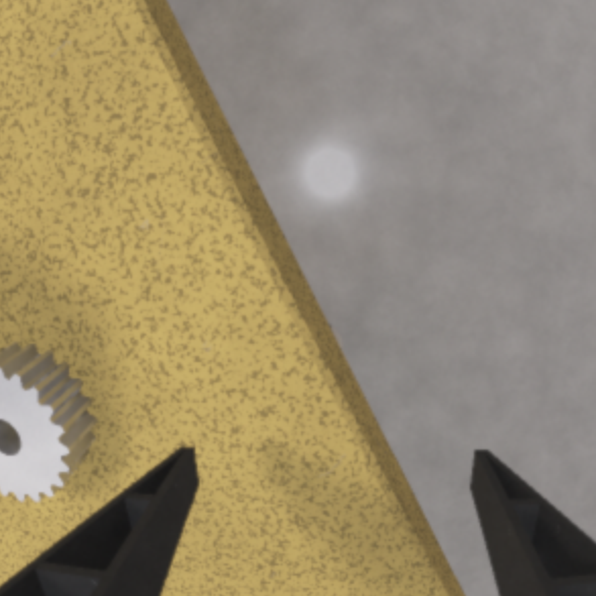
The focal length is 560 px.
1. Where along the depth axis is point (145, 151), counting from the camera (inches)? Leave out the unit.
5.1
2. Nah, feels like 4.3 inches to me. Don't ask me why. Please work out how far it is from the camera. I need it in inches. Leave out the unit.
5.1
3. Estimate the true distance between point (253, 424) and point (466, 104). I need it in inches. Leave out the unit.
31.5
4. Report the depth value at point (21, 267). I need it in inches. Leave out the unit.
5.5
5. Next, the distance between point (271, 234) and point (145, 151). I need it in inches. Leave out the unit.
1.5
